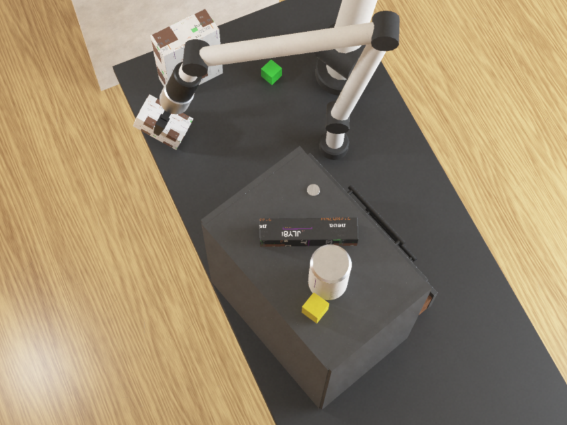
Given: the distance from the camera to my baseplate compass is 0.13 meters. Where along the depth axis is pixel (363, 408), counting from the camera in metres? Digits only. 2.14
